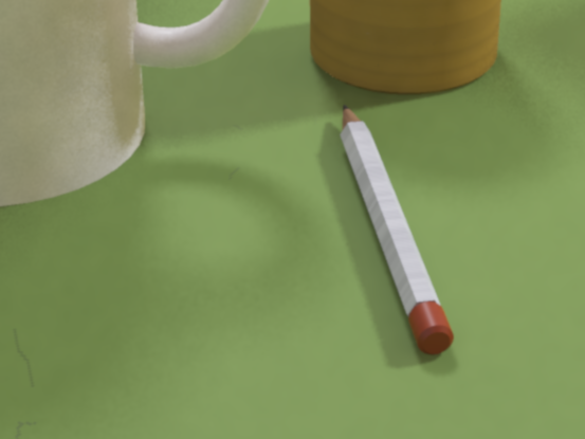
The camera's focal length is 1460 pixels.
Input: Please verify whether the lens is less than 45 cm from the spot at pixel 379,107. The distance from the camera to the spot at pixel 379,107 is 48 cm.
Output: no
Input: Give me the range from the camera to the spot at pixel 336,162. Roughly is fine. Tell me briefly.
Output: Depth: 45 cm.
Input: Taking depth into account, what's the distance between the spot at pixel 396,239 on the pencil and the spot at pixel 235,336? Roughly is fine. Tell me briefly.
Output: I get 5 cm.
